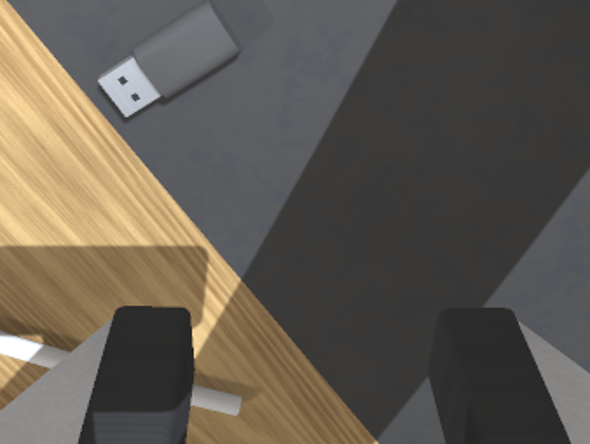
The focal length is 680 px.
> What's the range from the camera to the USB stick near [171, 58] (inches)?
6.7
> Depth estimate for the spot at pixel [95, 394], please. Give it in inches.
3.3
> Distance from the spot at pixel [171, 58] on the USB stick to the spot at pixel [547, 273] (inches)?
5.3
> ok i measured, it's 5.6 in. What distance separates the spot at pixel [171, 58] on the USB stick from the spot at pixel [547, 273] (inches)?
5.6
